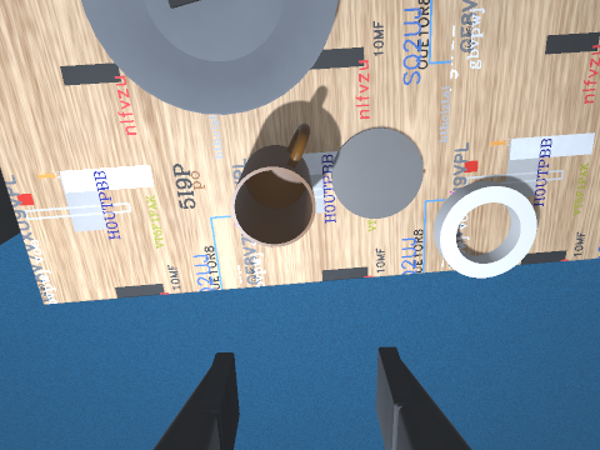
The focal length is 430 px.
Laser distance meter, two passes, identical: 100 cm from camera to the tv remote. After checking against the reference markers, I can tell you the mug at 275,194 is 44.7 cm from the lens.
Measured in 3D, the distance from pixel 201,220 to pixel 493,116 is 31.6 cm.
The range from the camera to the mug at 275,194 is 44.7 cm.
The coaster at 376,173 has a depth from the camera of 44.2 cm.
